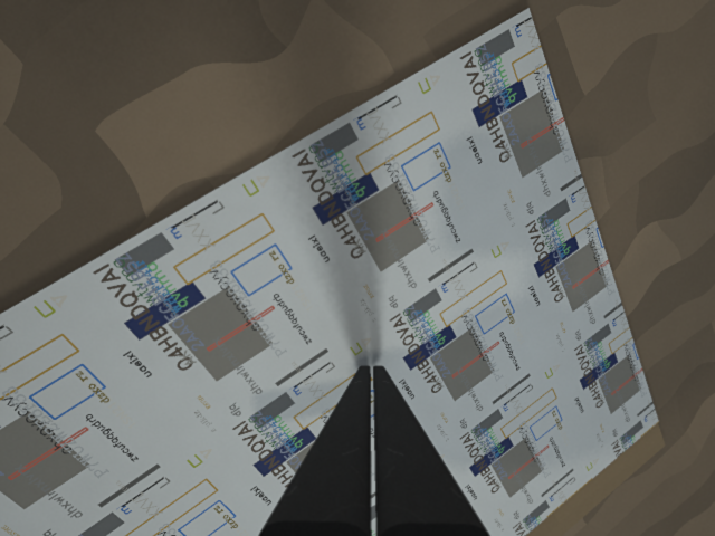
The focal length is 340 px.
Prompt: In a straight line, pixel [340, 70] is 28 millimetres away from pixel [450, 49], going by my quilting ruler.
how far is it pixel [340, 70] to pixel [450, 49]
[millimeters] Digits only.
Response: 28

